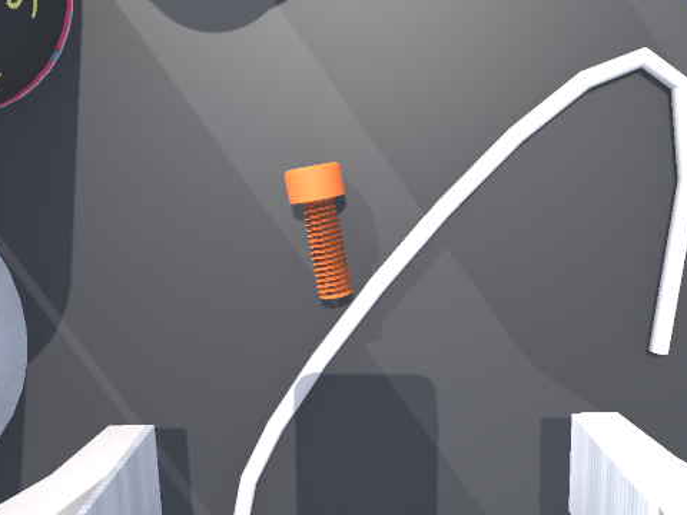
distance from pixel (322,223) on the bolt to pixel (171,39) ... 5.3 cm
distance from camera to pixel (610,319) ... 13.8 cm
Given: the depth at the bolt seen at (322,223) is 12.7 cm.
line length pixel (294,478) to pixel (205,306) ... 4.8 cm
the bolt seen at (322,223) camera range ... 12.7 cm
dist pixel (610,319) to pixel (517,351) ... 2.3 cm
